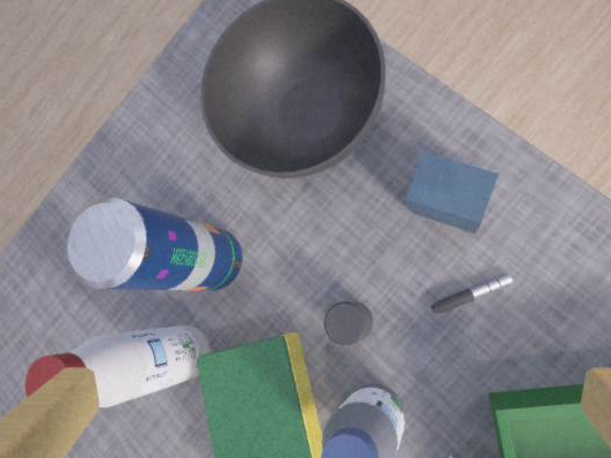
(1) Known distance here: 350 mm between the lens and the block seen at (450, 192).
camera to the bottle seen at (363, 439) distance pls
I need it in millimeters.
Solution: About 291 mm
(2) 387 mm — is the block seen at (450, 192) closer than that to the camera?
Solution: Yep
